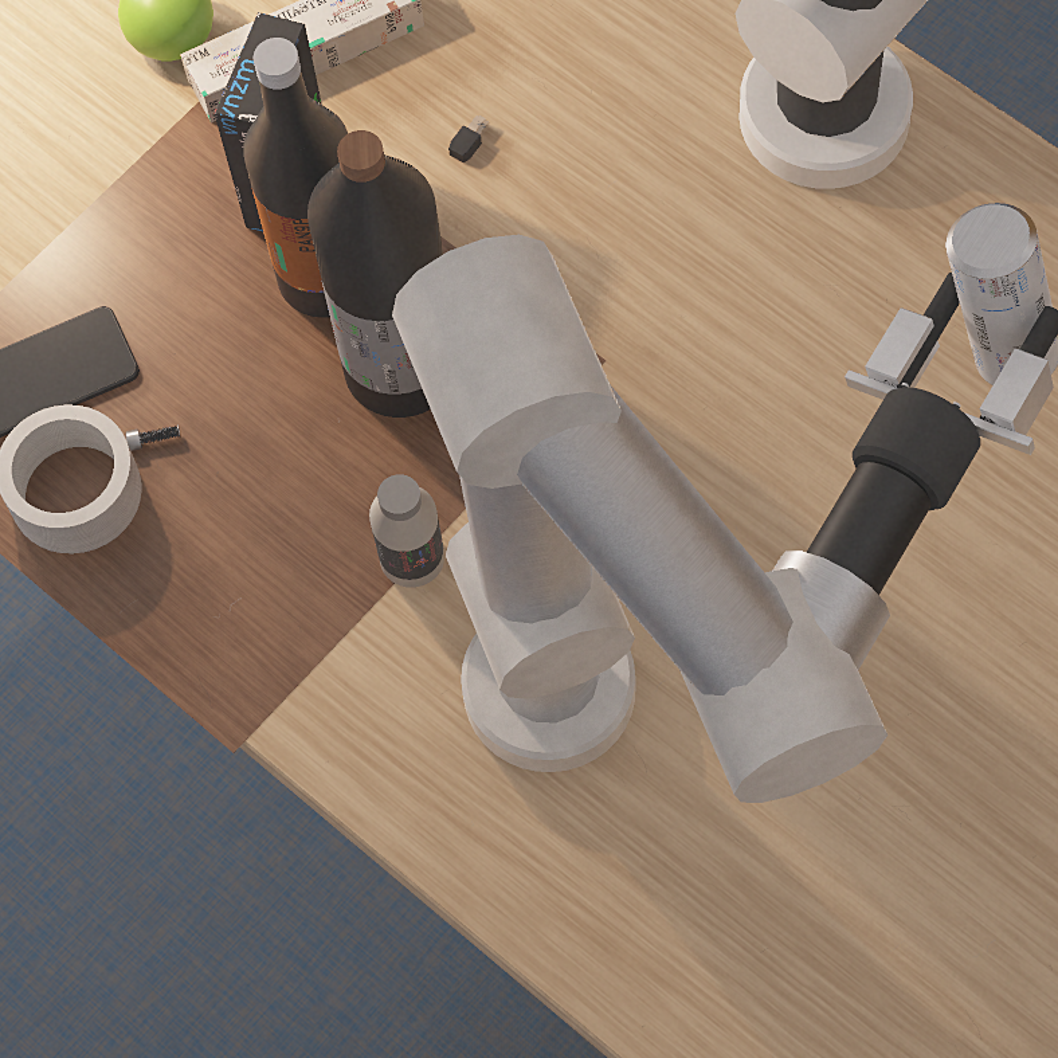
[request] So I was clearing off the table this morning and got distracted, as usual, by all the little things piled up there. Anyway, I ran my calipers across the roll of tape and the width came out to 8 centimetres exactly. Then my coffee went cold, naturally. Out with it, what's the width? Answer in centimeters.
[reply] 8
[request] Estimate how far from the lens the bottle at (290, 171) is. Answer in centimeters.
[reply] 154
